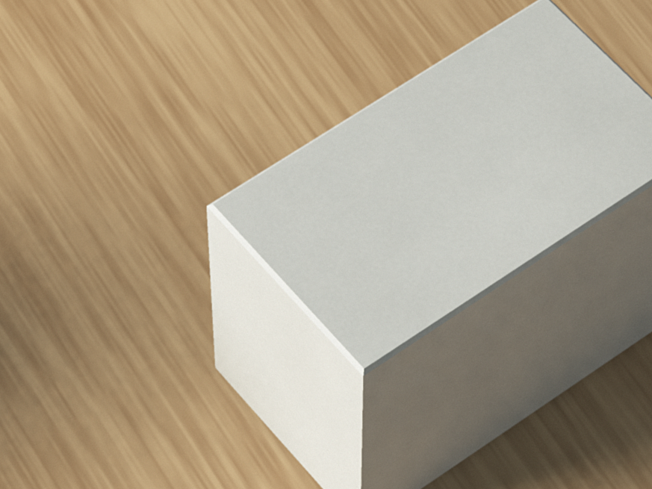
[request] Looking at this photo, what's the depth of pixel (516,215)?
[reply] 58.3 centimeters
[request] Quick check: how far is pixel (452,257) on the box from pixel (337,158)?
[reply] 3.1 centimeters
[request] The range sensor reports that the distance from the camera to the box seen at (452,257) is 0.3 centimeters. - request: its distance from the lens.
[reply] I think there's been a mix-up: it looks like 57.8 centimeters, not 0.3 centimeters.
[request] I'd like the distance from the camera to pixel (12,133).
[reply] 66.5 centimeters
